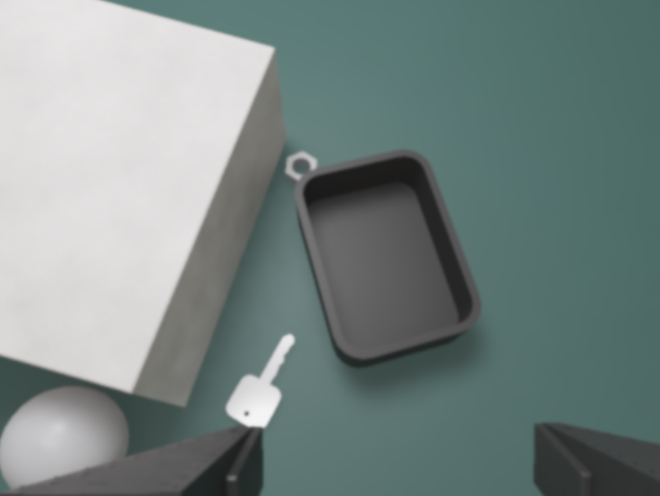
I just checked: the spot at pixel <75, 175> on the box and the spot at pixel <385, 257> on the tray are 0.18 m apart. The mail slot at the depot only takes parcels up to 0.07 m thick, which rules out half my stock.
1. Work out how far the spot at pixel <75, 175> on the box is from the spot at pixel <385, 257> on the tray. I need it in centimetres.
18 cm.
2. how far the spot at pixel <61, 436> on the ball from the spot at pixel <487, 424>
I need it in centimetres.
22.6 cm.
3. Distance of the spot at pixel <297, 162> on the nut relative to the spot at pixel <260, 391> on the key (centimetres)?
15.3 cm.
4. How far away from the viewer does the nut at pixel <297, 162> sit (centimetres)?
35.6 cm.
